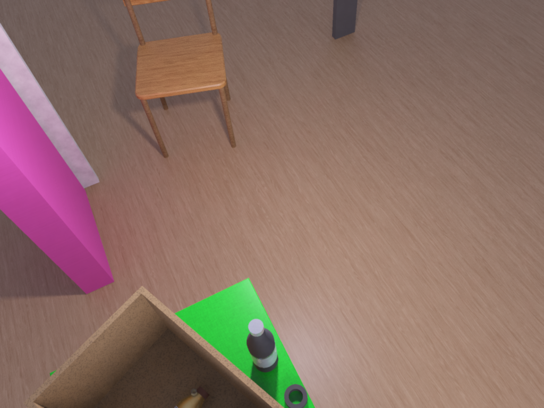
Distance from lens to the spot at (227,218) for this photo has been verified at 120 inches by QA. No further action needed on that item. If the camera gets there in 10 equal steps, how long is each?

12 inches

